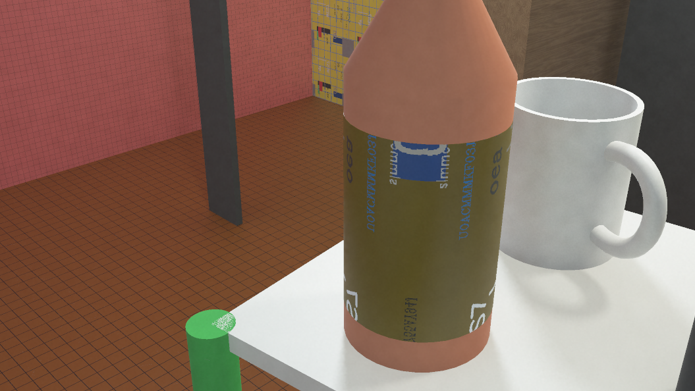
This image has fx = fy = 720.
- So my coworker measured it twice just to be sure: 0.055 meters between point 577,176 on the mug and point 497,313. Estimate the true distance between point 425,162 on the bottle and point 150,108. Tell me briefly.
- 2.832 meters
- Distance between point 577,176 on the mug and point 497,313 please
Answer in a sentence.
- It's 0.055 meters, as stated.
